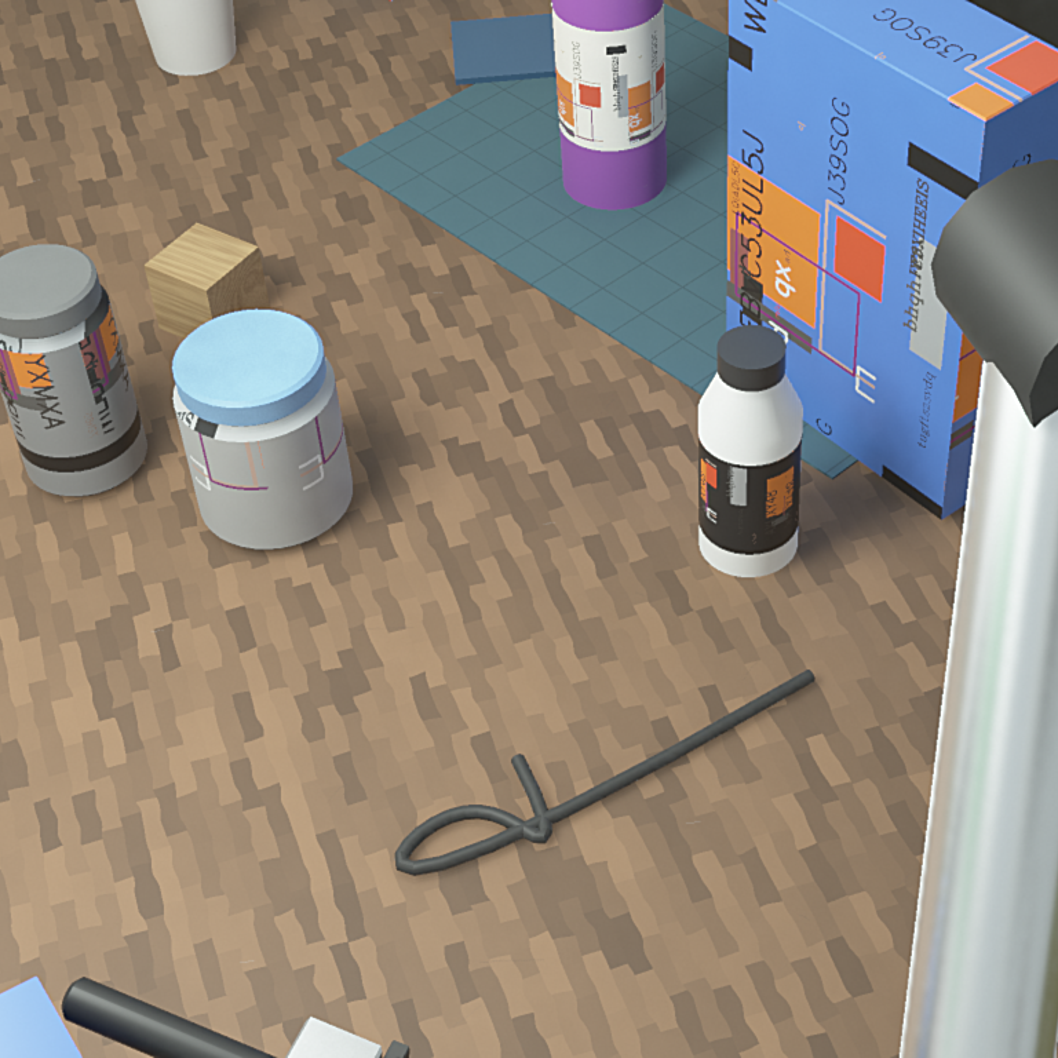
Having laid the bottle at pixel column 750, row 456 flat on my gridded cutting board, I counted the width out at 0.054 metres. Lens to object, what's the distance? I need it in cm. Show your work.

Physical span ≈ 5.4 cm (from the question)
Edges: (699, 451), (801, 451)
Span in the image = 801 - 699 = 102 px
Focal length ≈ 2060 px
Depth = focal length × physical span / span in the image = 2060 × 5.4 / 102 = 109.1 cm
